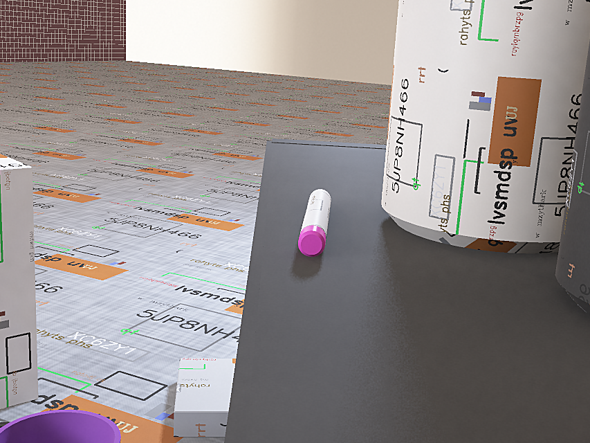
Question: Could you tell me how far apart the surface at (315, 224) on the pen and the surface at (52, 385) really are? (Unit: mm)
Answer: 489 mm

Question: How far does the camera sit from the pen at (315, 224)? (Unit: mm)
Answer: 267 mm

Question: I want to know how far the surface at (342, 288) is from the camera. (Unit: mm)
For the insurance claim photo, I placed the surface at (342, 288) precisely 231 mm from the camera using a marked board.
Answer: 231 mm

